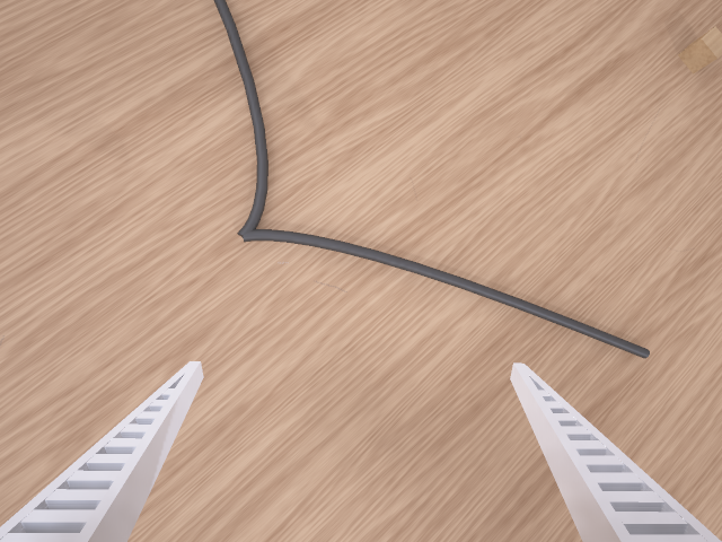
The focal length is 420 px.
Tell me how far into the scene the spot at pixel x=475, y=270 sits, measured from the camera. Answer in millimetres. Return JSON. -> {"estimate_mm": 238}
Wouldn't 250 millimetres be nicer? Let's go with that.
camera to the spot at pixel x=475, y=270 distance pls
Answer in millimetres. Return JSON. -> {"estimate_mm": 238}
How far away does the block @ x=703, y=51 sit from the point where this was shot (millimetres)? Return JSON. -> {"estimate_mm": 276}
